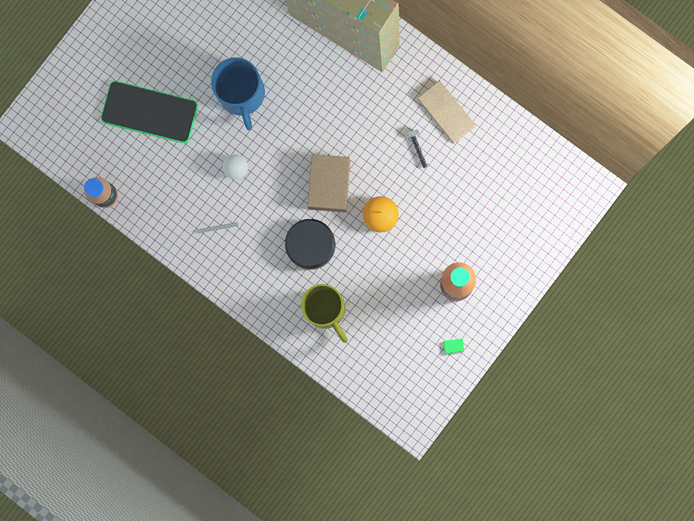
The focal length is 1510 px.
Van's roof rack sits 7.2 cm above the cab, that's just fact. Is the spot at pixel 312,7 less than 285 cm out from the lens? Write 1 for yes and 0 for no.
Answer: 1
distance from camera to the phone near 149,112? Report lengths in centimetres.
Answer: 261 cm
